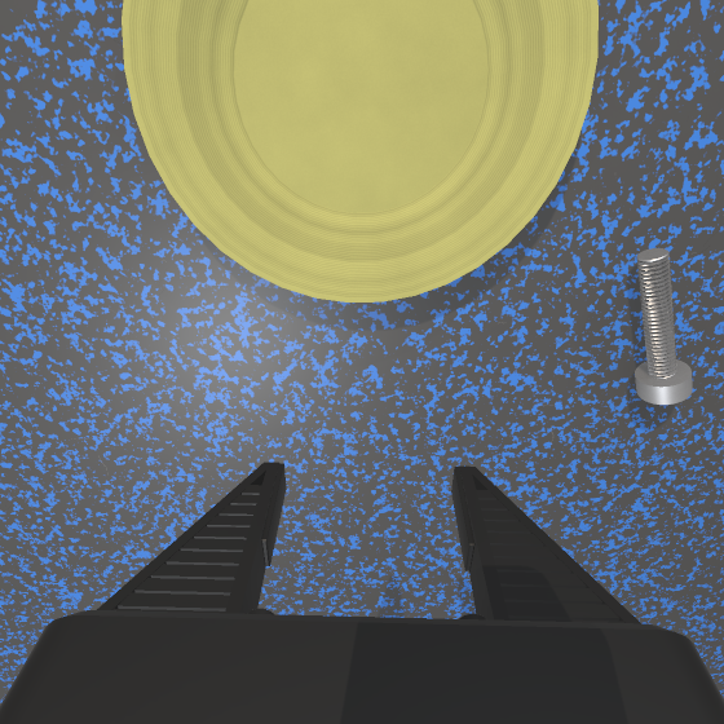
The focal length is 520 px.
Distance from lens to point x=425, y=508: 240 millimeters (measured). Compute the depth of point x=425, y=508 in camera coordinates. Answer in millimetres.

240 millimeters

